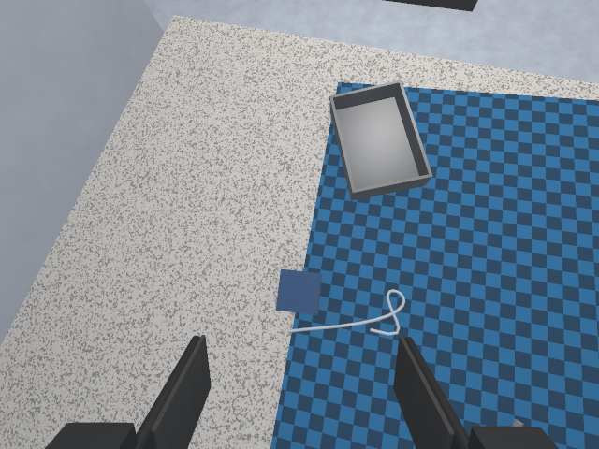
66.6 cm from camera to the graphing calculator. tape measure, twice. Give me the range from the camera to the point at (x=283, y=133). 39.7 cm
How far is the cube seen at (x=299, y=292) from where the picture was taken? 29.3 cm
